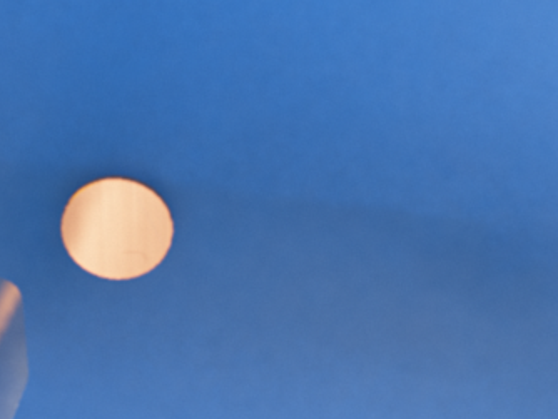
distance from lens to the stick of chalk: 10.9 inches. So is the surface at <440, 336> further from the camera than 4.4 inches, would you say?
yes
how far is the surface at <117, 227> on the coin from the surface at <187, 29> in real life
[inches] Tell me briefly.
Estimated: 1.4 inches.
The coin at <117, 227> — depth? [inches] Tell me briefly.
It's 6 inches away.
